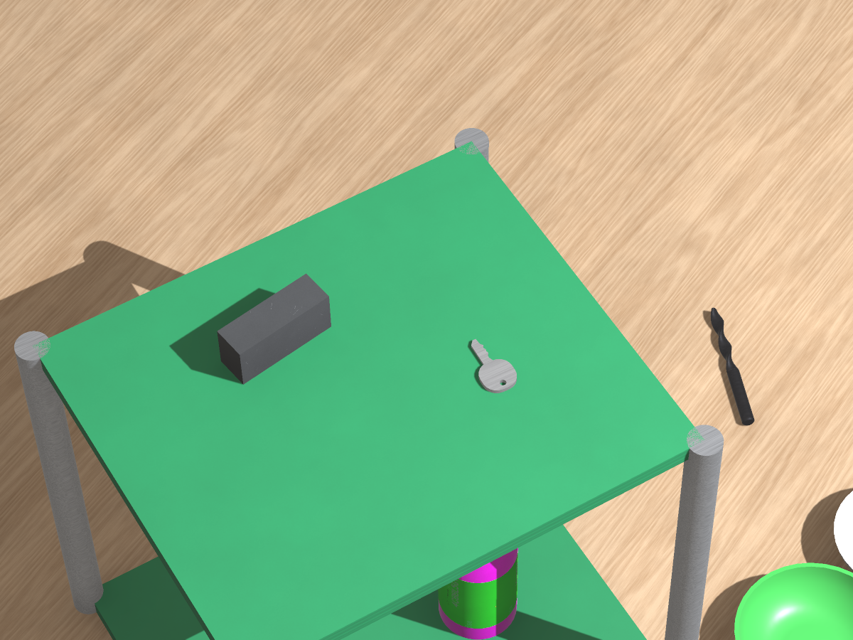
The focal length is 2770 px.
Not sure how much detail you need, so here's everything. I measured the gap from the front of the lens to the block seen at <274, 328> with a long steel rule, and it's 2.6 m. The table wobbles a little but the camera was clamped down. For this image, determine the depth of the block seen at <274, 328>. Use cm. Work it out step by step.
Distance ≈ 260.0 cm (your figure)
No estimate is needed, so the answer is 260.0 cm.
